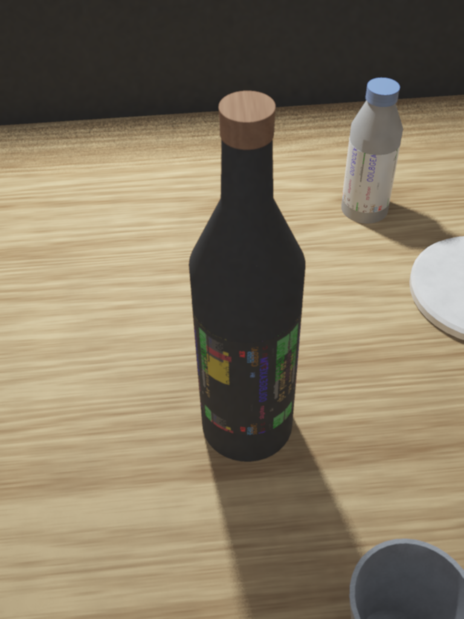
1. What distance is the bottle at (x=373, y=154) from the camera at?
Approximately 27.8 in
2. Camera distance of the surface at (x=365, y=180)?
Approximately 28.8 in
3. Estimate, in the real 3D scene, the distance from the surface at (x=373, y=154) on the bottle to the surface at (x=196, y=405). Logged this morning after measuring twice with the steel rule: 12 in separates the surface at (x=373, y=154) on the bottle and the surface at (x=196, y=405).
12 in
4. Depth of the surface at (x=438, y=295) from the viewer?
Approximately 27 in
